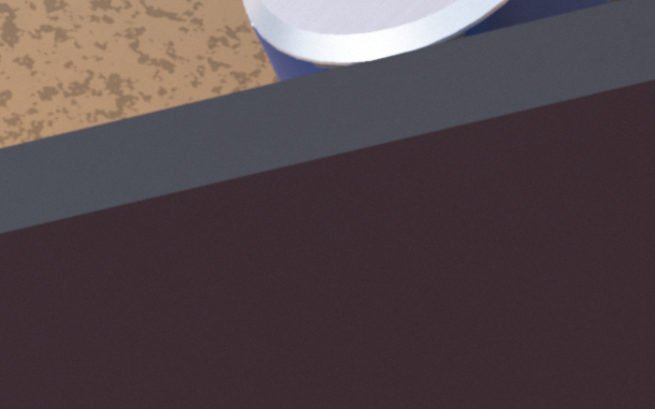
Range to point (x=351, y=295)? 98.5 centimeters
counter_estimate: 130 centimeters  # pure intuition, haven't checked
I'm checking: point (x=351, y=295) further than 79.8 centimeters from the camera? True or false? true
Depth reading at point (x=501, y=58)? 96.7 centimeters
